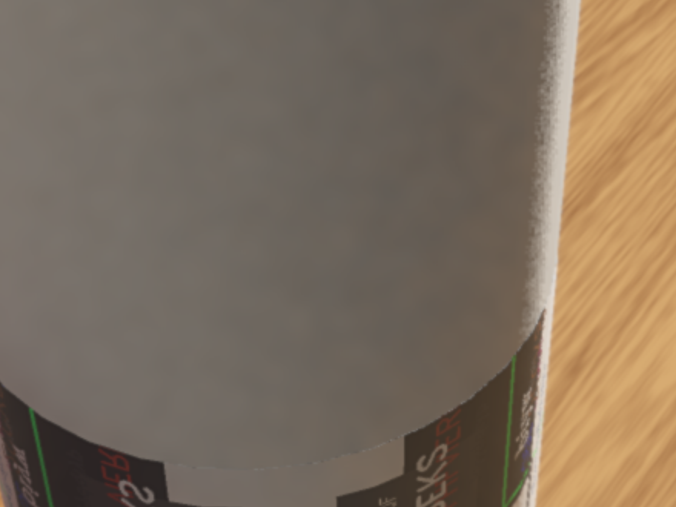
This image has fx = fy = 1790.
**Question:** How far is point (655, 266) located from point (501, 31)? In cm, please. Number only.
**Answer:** 28.4

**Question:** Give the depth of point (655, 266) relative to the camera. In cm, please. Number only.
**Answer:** 47.3

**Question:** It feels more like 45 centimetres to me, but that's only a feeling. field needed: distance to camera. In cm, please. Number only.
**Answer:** 47.3

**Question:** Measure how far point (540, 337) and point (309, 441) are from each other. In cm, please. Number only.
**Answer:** 4.3

